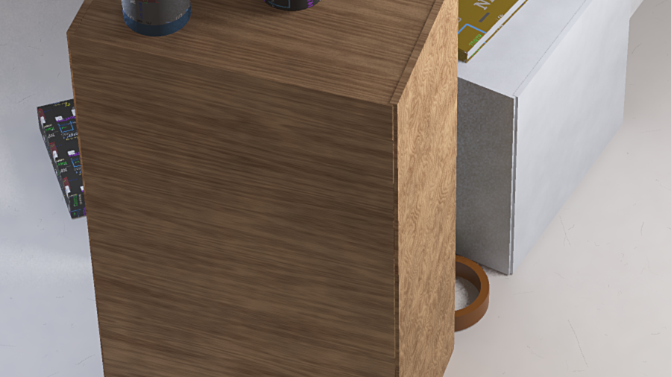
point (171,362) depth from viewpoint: 3.4 m
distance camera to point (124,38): 3.1 m
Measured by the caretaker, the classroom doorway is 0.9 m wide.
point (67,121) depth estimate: 3.8 m
